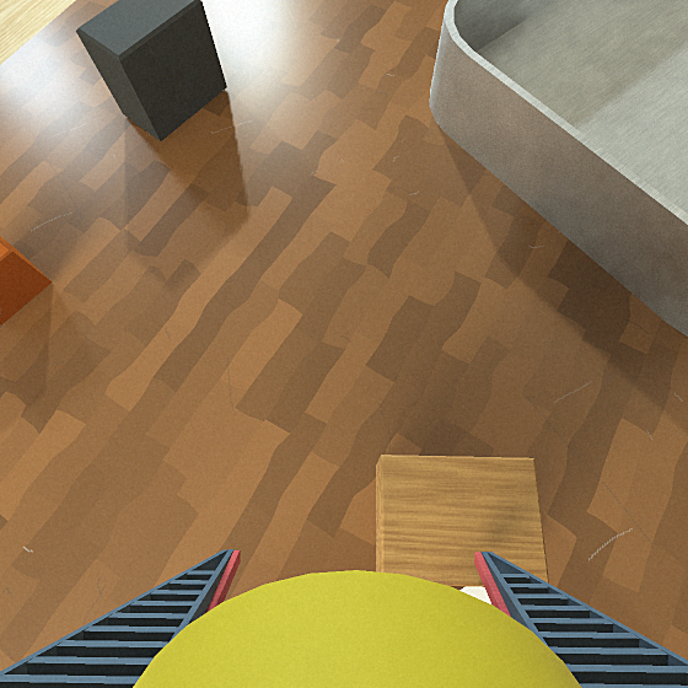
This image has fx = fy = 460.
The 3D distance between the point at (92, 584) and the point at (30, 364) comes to 10.1 cm.
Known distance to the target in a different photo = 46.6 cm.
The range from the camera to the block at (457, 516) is 14.9 cm.
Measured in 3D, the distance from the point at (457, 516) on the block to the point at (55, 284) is 21.2 cm.
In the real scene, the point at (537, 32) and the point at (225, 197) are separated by 21.4 cm, point to point.
